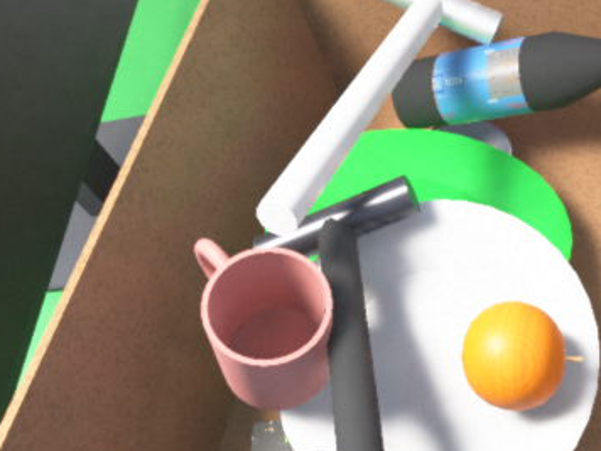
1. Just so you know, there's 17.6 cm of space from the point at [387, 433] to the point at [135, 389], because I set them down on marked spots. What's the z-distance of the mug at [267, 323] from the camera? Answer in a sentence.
Measured from the camera, the mug at [267, 323] is 52.4 cm away.
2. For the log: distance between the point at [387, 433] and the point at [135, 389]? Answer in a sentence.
The Euclidean distance from the point at [387, 433] to the point at [135, 389] measures 17.6 cm.
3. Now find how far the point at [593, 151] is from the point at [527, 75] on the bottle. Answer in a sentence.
A string stretched from the point at [527, 75] on the bottle to the point at [593, 151] would measure 12.3 cm.
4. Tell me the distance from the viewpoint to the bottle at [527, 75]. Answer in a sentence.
The depth of the bottle at [527, 75] is 60.7 cm.
